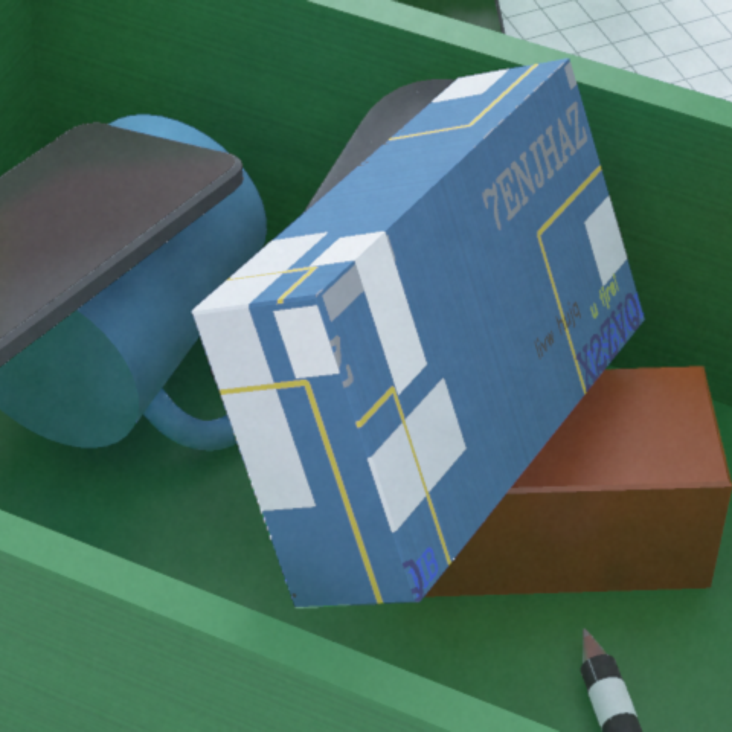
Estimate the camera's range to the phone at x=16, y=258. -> 741 millimeters
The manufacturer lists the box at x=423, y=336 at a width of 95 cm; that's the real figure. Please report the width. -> That 95 cm doesn't fit this picture. I'd estimate 95 millimeters.
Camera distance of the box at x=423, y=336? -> 648 millimeters
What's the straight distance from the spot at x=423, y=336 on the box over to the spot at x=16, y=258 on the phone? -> 149 millimeters
